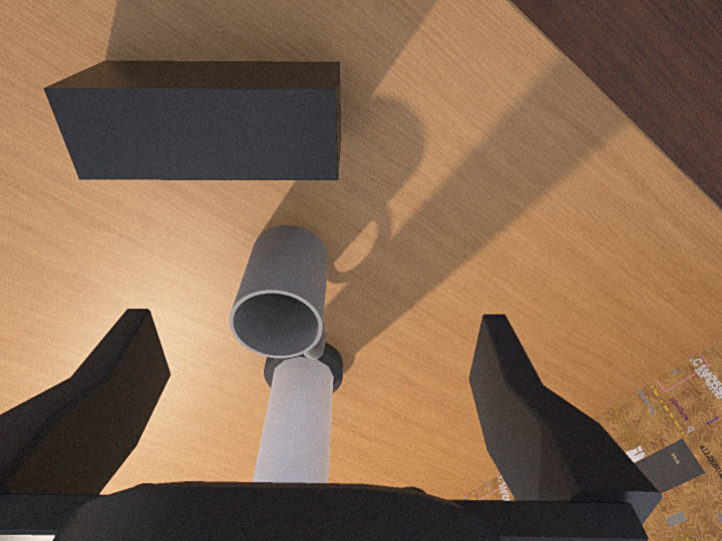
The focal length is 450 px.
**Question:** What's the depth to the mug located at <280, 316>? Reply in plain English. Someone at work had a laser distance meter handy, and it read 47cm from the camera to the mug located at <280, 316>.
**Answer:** 47cm, as you mentioned.

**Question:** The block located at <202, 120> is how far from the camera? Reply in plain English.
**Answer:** The camera is 31.2cm from the block located at <202, 120>.

